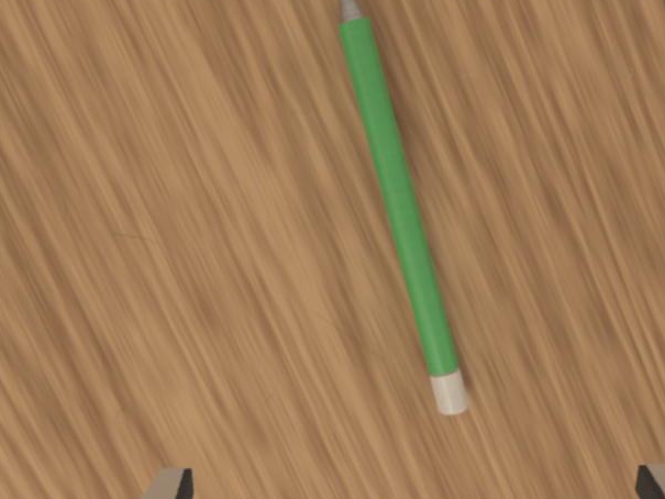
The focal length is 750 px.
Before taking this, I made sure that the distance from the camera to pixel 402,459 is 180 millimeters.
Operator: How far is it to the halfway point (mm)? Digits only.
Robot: 90
